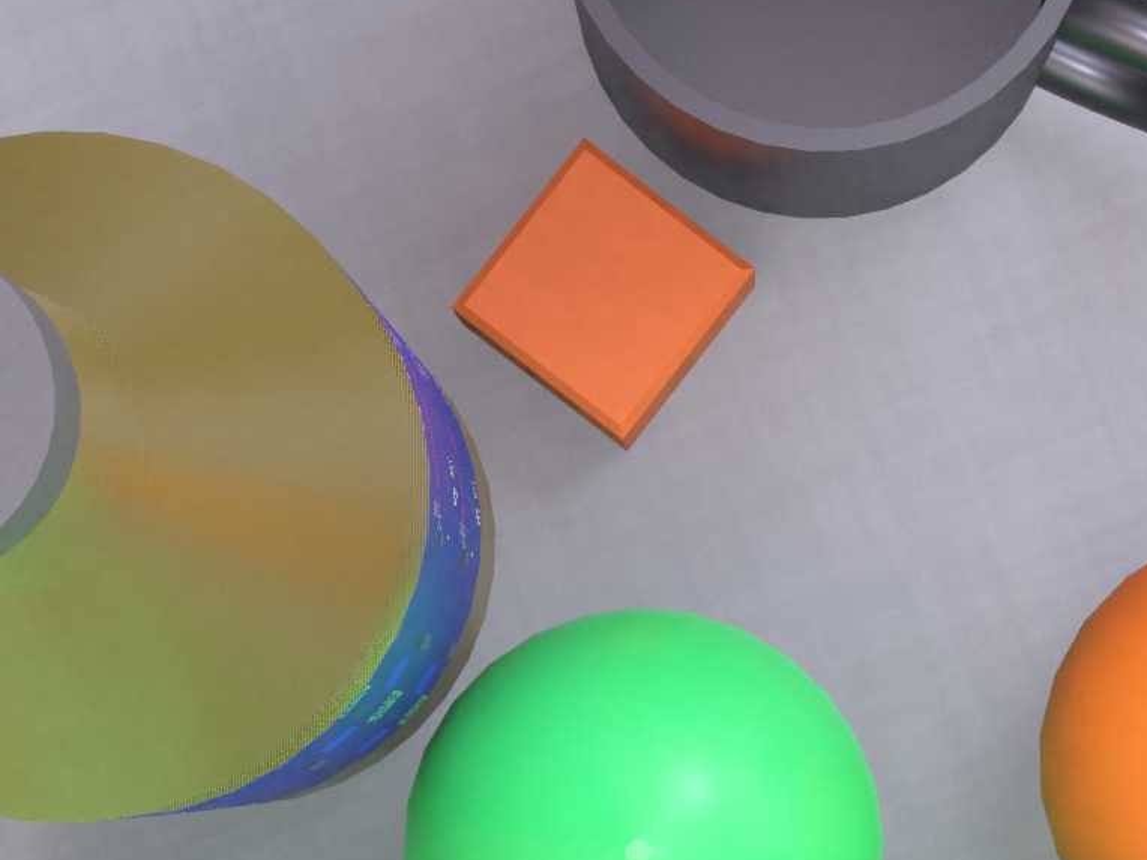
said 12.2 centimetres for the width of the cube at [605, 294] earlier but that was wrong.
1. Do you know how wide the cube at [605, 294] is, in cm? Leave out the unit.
3.2
